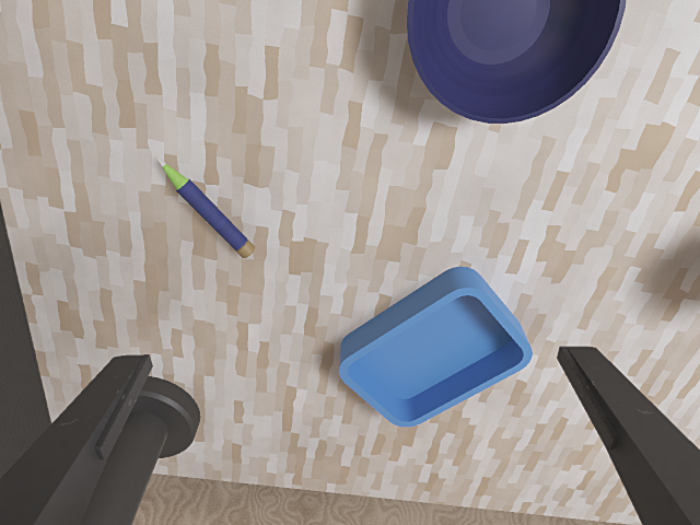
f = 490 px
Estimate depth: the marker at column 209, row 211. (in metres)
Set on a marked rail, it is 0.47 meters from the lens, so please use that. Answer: It's 0.47 meters away.
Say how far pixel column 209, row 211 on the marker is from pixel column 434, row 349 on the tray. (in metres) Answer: Straight line: 0.293 meters.
